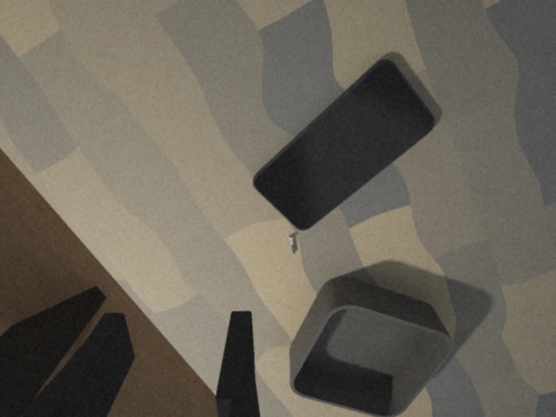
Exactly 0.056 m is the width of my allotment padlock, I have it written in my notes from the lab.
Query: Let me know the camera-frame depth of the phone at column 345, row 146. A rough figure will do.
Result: roughly 0.3 m
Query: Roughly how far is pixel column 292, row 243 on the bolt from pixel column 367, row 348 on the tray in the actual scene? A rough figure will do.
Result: roughly 0.17 m
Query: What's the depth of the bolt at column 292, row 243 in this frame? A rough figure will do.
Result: roughly 0.35 m
